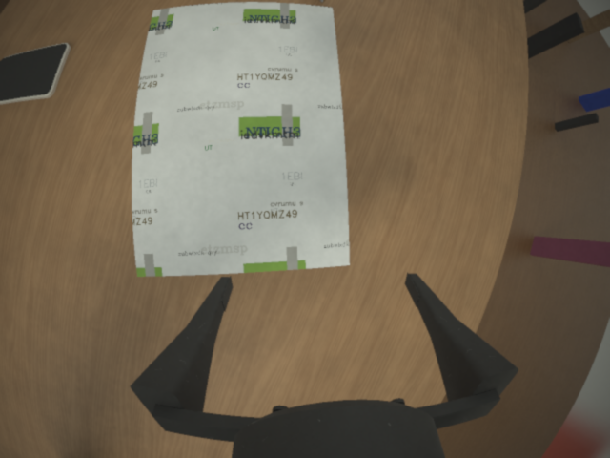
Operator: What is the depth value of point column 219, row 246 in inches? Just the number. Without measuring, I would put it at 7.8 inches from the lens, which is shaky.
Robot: 9.9
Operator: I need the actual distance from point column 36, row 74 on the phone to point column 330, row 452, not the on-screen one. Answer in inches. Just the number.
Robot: 16.7
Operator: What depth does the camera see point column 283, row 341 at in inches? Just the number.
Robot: 10.5
